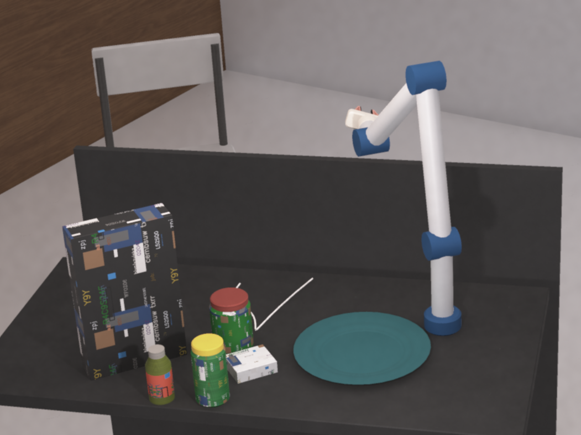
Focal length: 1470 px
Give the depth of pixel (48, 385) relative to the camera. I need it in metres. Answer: 2.79
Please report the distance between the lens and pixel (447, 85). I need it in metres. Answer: 6.22
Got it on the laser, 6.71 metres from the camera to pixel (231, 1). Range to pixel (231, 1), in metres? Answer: 6.71
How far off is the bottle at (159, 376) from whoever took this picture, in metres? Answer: 2.67
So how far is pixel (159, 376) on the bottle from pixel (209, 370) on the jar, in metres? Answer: 0.1
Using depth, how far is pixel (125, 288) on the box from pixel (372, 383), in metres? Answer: 0.49
